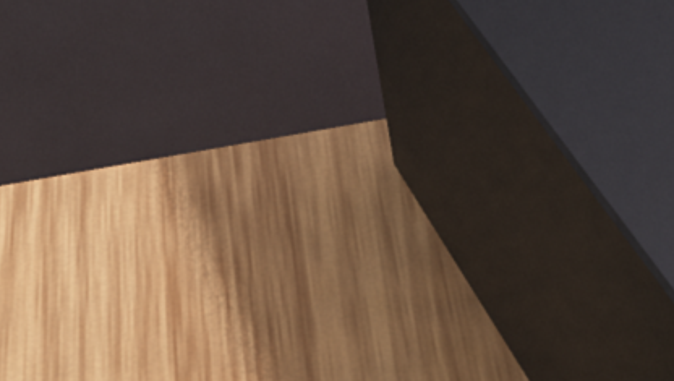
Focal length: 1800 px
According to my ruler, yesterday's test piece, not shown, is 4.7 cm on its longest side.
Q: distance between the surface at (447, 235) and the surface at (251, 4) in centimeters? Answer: 22.6 cm
